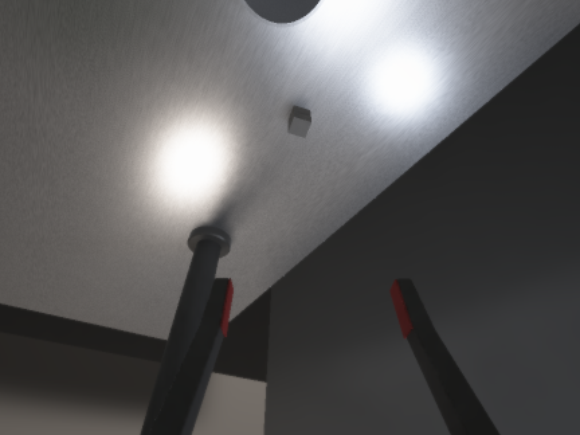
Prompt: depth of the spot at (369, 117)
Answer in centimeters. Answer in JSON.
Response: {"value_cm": 39}

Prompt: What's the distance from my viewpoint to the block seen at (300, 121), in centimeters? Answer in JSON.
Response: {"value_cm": 35.6}

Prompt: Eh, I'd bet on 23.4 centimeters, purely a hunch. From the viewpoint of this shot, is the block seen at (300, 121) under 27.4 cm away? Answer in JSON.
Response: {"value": false}

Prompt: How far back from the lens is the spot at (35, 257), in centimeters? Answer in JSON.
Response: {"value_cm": 63.6}

